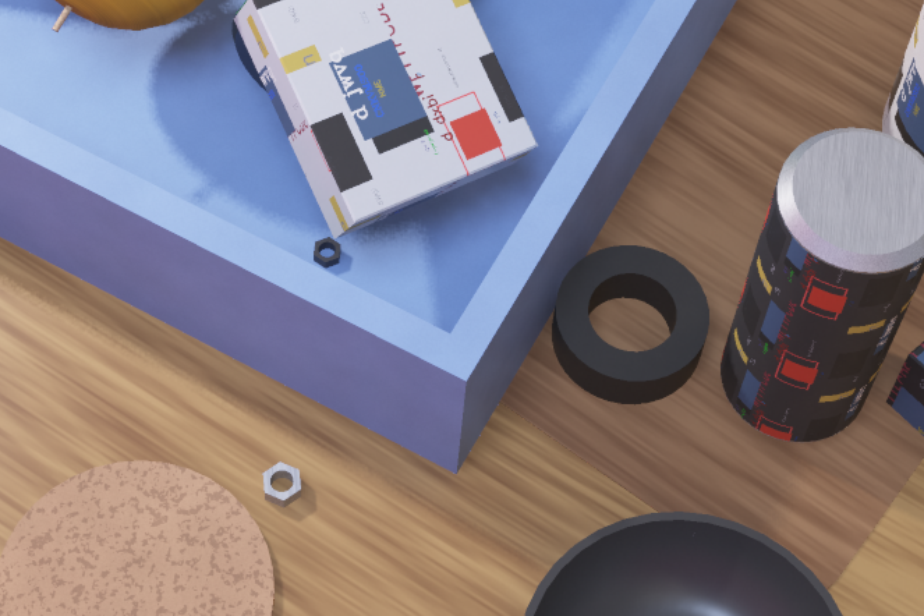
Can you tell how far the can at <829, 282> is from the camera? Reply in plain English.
707 millimeters or so.

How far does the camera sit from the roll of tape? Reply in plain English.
Somewhere near 828 millimeters.

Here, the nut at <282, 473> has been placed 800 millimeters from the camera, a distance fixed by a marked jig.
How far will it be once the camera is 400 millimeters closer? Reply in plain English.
That comes to 400 millimeters.

